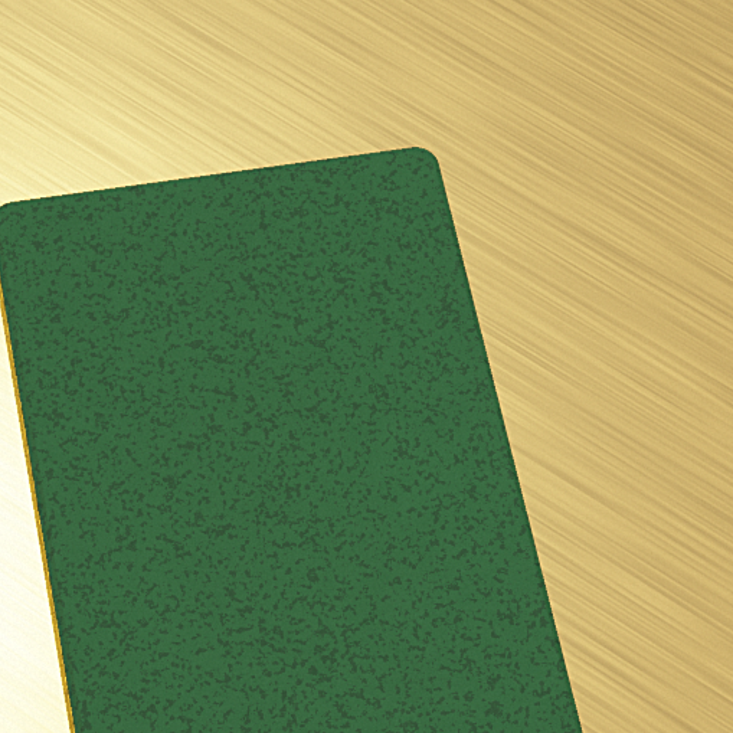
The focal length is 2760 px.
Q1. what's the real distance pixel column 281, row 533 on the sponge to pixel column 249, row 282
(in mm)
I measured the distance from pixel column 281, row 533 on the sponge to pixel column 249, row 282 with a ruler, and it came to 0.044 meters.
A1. That's given as 44 mm.

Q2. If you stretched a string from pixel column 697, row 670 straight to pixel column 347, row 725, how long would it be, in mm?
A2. I get 67 mm.

